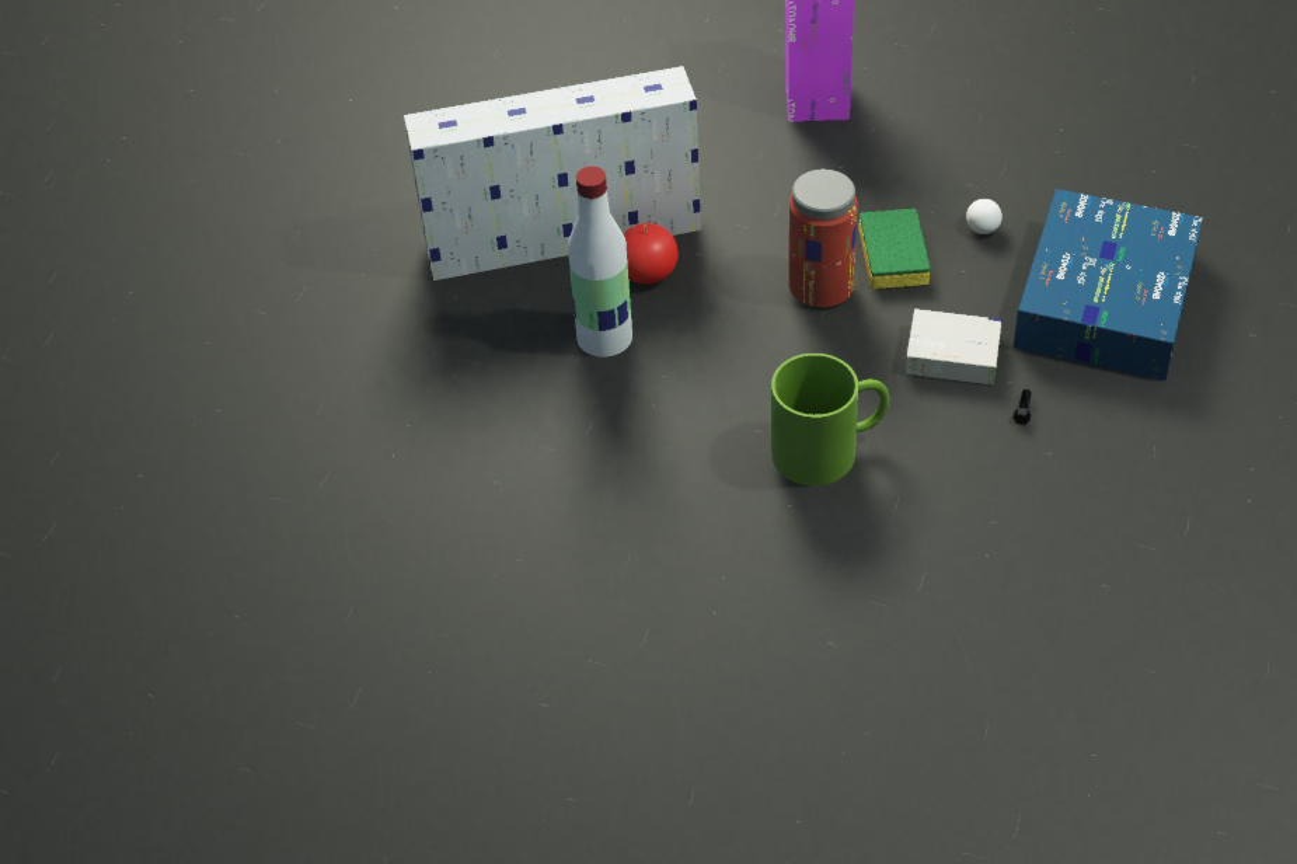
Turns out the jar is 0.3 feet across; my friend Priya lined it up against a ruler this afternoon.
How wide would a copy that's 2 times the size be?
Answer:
0.6 feet
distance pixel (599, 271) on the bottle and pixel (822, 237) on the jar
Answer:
Around 1.1 feet
